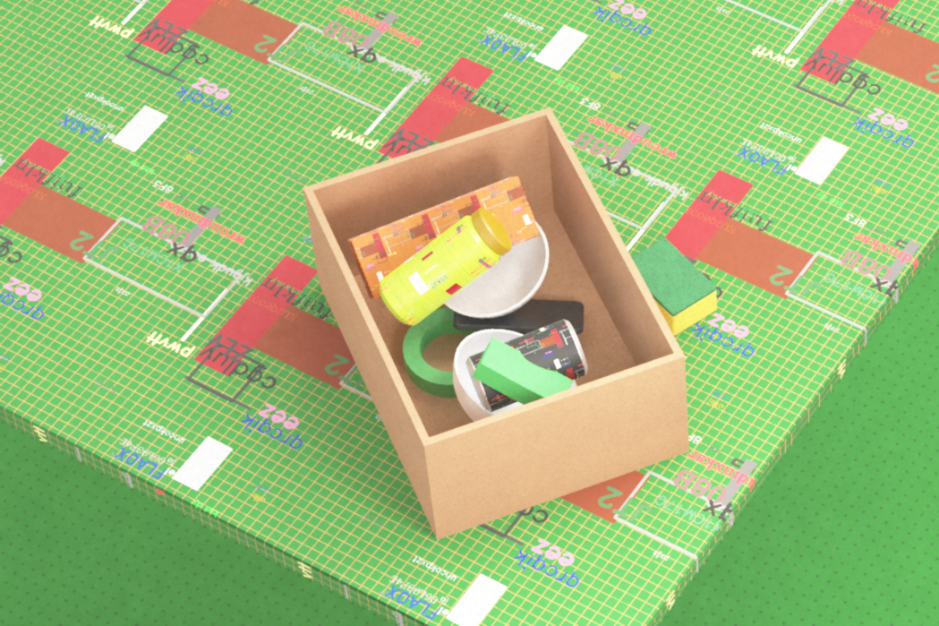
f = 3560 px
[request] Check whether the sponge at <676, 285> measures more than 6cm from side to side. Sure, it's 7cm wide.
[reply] Yep
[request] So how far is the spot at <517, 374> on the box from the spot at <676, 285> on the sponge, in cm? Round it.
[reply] 33
